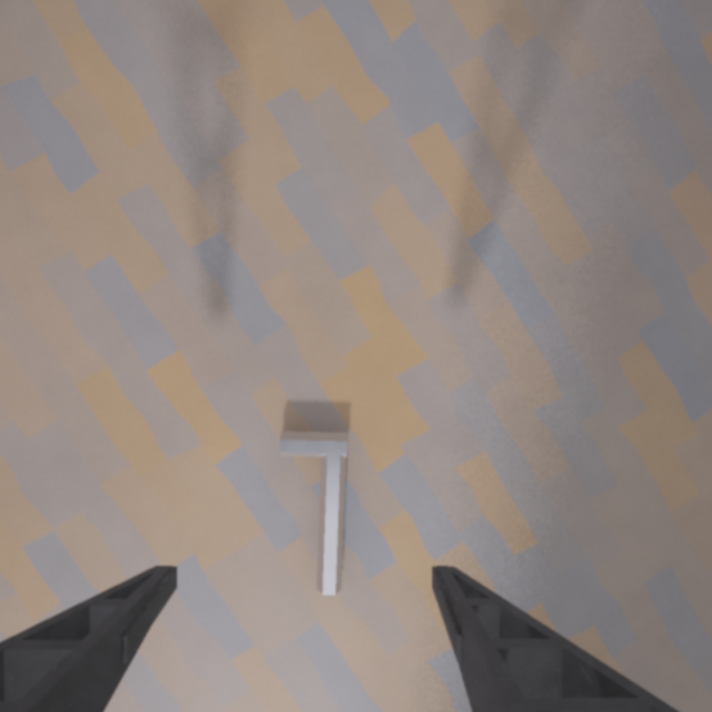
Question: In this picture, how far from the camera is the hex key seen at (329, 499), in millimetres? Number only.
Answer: 173

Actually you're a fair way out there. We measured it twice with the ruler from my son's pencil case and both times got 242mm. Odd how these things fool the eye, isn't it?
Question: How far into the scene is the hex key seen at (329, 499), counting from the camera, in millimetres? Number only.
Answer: 242

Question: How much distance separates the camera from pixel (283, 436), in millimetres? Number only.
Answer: 241

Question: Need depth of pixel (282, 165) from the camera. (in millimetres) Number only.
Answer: 241

